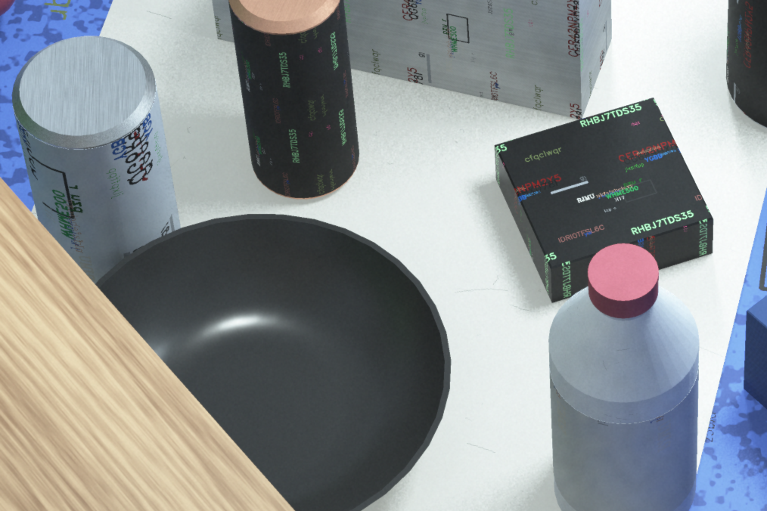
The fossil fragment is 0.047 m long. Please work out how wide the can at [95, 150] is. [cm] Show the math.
Depth ≈ 170.5 cm
Endpoints: (28, 173), (166, 142)
Size in pixels = √((166 - 28)² + (173 - 142)²) = 141 px
Focal length ≈ 3690 px
Actual size = depth · size in pixels / focal length = 170.5 · 141 / 3690 = 6.5 cm
